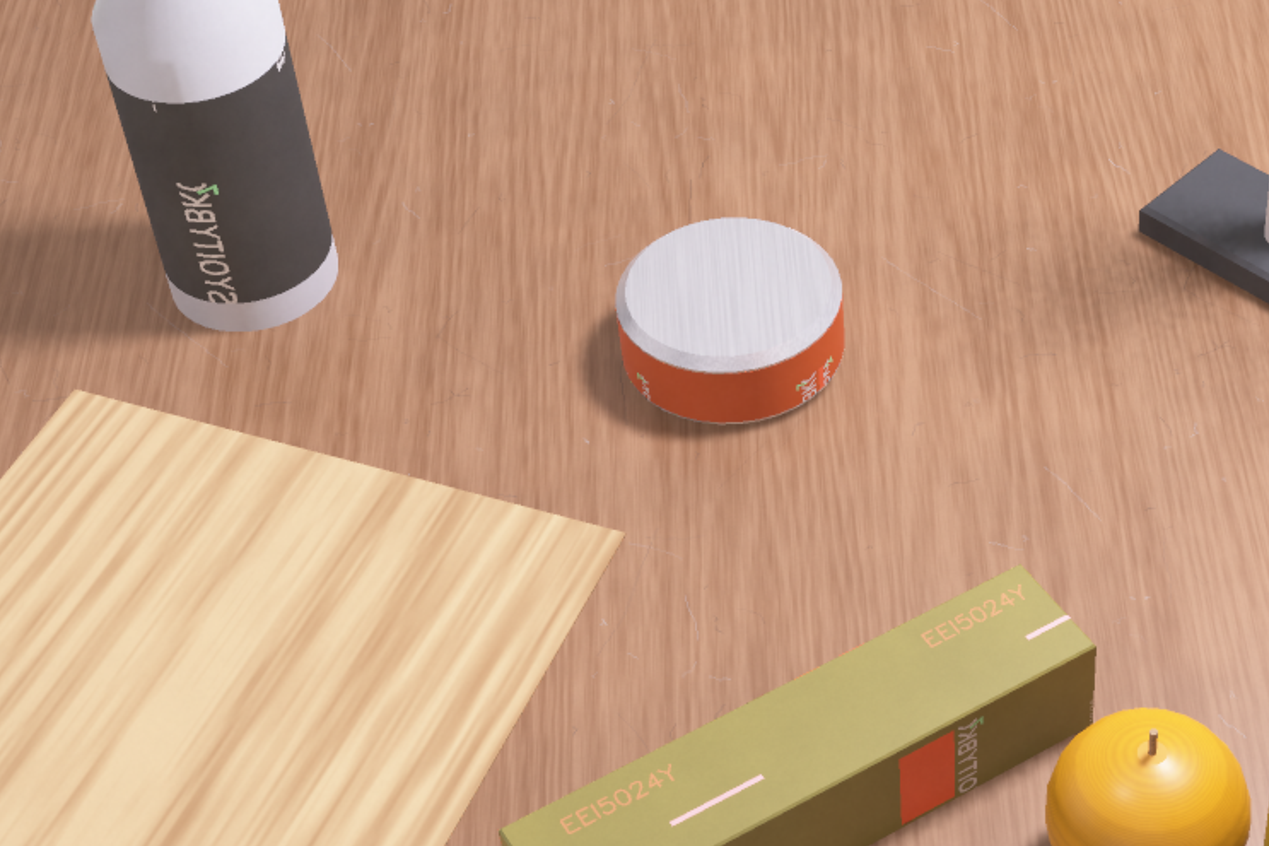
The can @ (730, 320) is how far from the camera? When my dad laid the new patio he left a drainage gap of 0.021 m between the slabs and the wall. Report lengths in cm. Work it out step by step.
Actual size ≈ 8.3 cm
Edges: (617, 320), (842, 320)
Size in pixels = 842 − 617 = 225 px
Focal length ≈ 2600 px
Distance from the camera = focal length × actual size / size in pixels = 2600 × 8.3 / 225 = 95.9 cm
